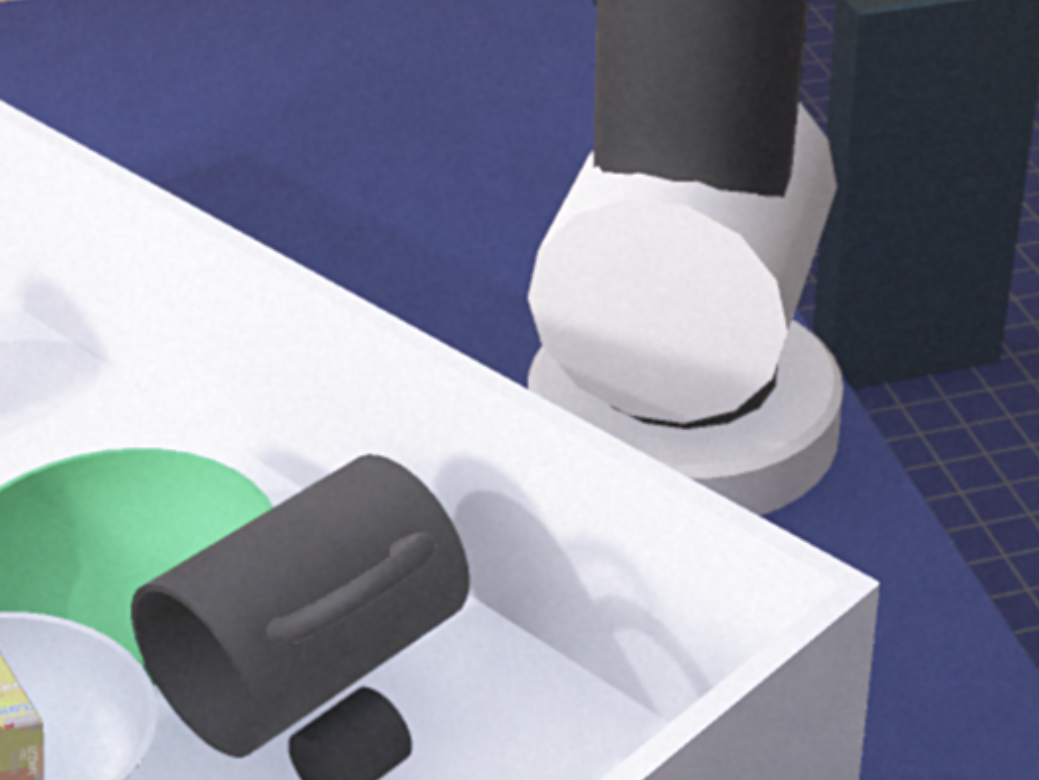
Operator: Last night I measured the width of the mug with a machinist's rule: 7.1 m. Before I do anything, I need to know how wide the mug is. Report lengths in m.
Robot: 7.1 m can't be right. It looks like about 0.07 m.
